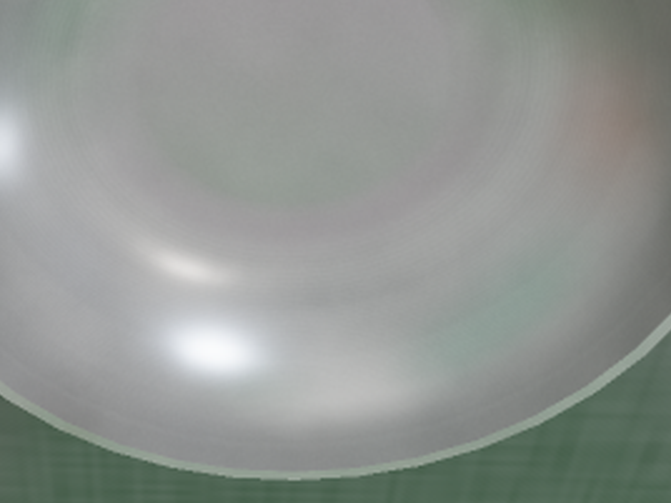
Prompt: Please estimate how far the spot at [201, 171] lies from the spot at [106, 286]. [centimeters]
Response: About 3.4 centimeters

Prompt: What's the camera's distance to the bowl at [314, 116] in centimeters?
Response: About 24.4 centimeters

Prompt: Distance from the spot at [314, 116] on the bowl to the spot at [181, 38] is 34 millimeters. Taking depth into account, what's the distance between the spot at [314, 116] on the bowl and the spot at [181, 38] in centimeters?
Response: 3.4 centimeters

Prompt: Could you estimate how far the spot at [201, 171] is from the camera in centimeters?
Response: About 25.1 centimeters

